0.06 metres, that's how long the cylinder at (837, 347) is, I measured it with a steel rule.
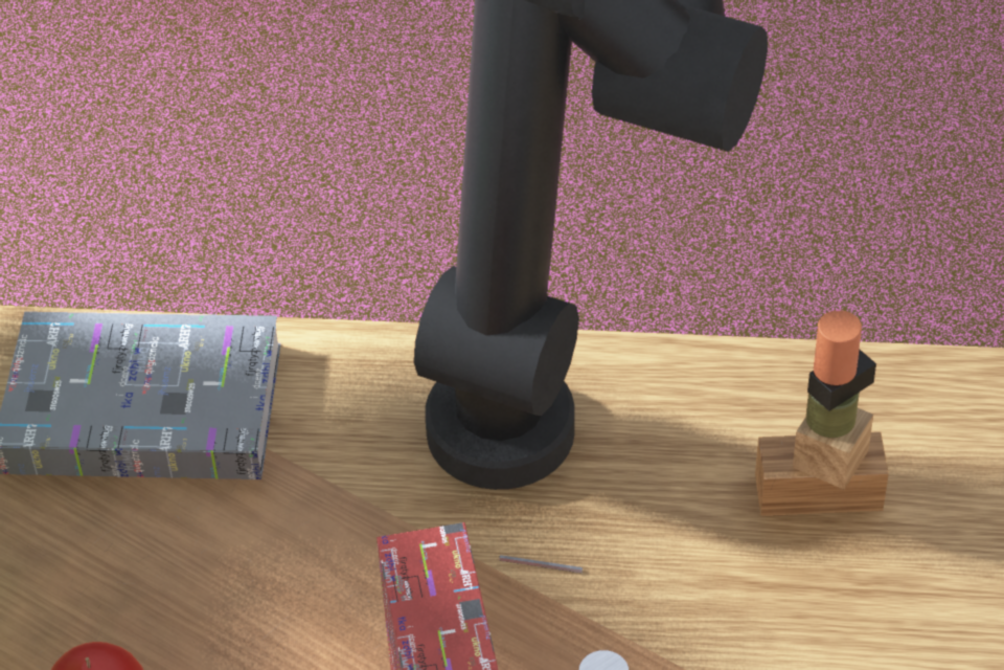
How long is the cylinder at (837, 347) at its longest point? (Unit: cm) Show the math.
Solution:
Real size = 6.0 cm, as given
Answer: 6.0 cm
